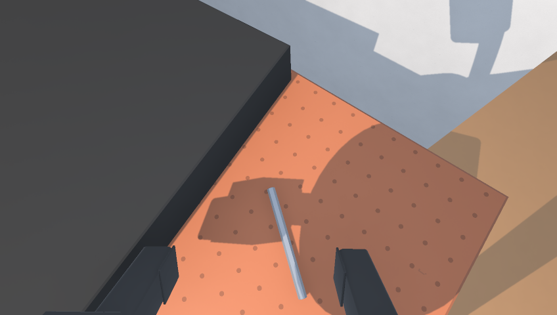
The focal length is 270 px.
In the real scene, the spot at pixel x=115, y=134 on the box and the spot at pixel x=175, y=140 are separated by 0.031 m, point to point.
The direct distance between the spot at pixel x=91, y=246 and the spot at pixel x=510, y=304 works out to 1.219 m.
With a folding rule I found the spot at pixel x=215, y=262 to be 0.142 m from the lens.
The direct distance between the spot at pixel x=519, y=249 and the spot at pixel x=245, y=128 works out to 1.199 m.
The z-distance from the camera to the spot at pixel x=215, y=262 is 0.142 m.
